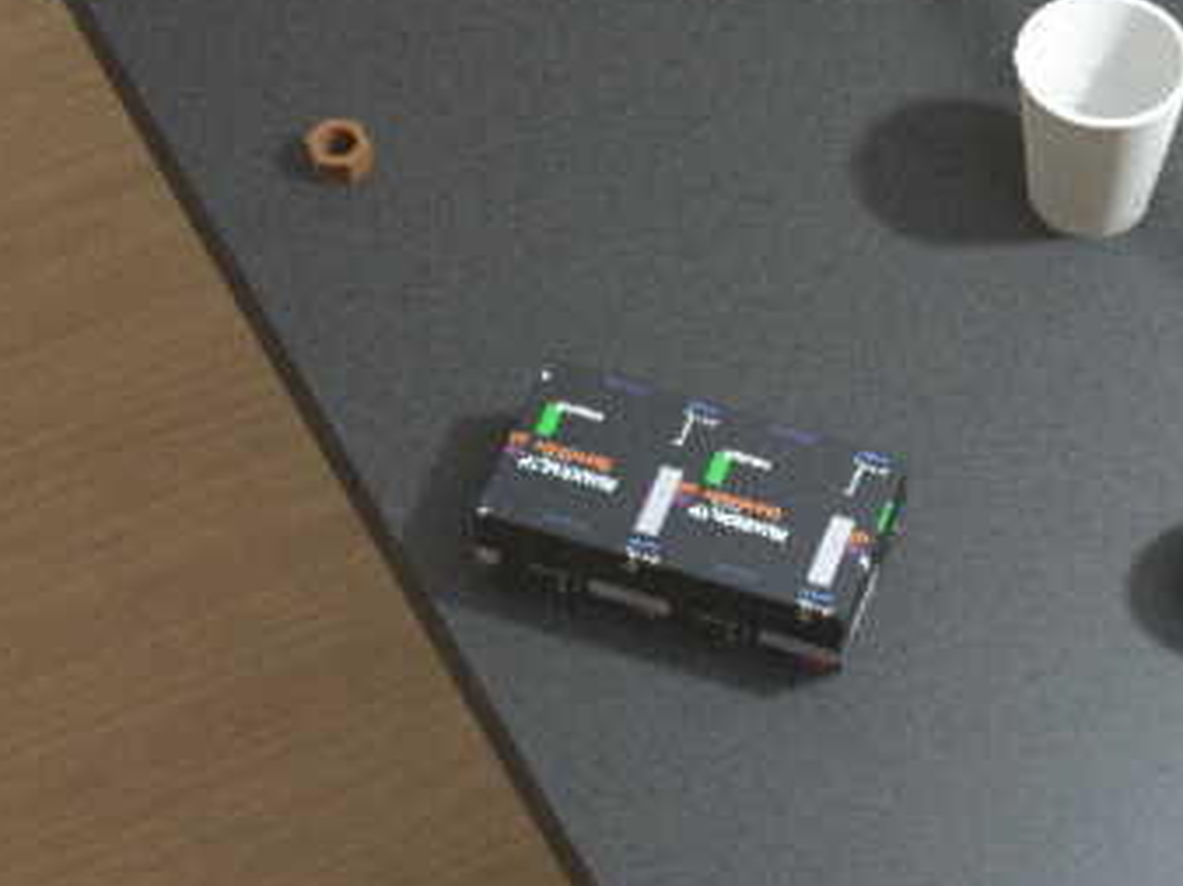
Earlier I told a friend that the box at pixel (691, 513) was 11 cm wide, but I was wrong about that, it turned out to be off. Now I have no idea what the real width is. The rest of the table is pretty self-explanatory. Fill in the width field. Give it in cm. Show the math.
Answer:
Distance from the camera: about 220.6 cm
Edge pixels: (658, 619), (721, 407)
Span in pixels = sqrt((721 - 658)^2 + (619 - 407)^2) = 221 px
Focal length: about 5320 px
Physical span = distance from the camera * span in pixels / focal length = 220.6 * 221 / 5320 = 9.2 cm
